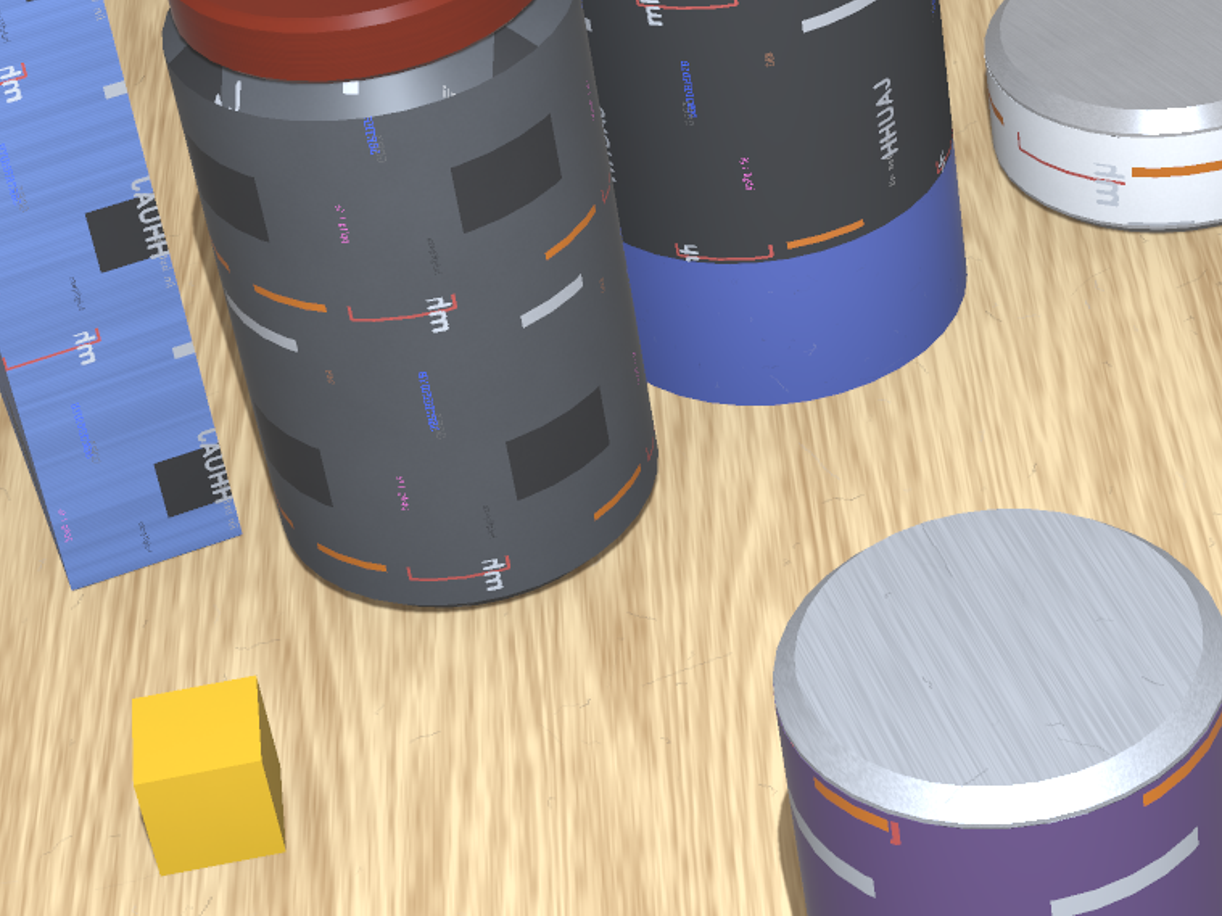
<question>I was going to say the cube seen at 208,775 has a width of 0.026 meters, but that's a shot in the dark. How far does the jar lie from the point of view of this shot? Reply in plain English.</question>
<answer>The distance between the lens and the jar is 0.713 meters.</answer>
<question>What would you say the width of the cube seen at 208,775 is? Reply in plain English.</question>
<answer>Measured across, the cube seen at 208,775 comes to 0.028 meters.</answer>
